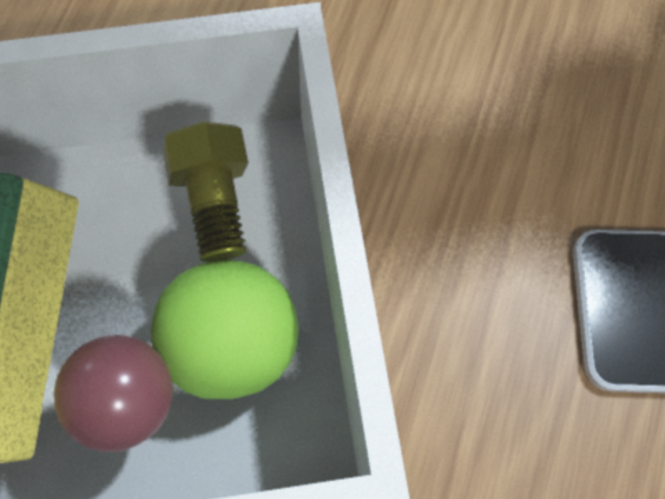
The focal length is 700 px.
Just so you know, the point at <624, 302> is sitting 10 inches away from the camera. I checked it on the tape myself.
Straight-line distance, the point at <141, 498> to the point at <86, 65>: 5.7 inches.
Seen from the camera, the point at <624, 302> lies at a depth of 10 inches.
